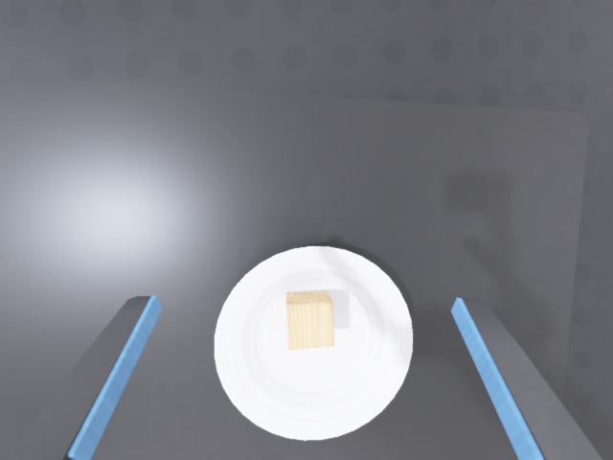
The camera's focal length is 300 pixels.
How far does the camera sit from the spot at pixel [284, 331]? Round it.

0.24 m

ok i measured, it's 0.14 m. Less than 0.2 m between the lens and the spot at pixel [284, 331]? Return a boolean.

True

